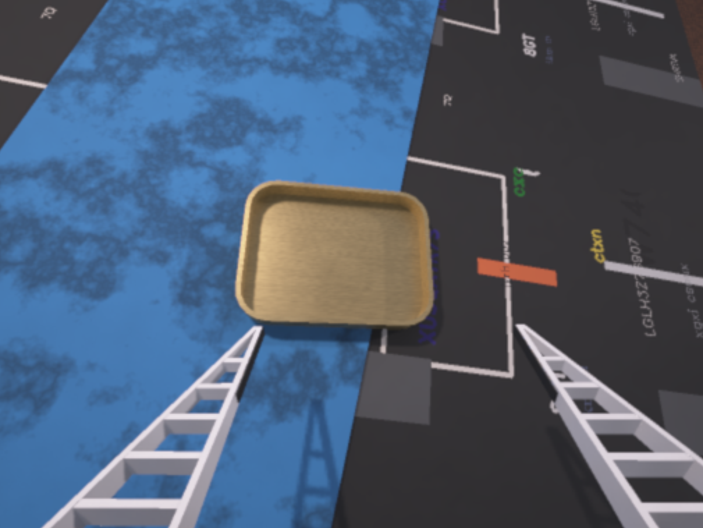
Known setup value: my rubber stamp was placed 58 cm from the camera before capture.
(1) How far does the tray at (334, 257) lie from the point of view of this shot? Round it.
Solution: It's about 22 cm away.
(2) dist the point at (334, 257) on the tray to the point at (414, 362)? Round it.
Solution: Estimated: 8 cm.
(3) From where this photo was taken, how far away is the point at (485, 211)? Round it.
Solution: Roughly 25 cm from the viewpoint.
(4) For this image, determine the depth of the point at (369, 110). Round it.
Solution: I'd estimate 26 cm.
